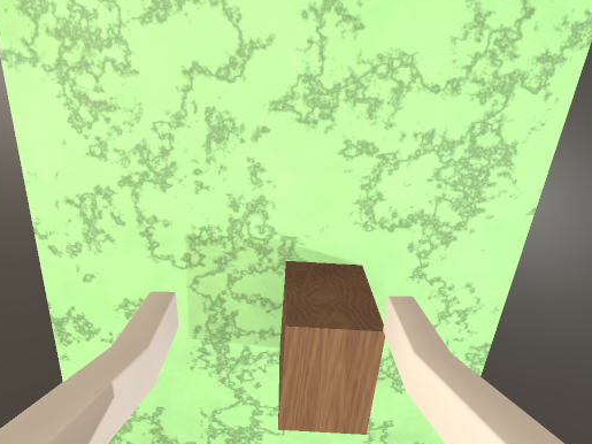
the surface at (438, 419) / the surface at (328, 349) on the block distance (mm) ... 152
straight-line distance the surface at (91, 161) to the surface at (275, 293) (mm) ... 182
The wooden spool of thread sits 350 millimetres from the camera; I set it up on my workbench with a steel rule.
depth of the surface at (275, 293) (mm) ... 333
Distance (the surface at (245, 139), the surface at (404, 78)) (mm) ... 119
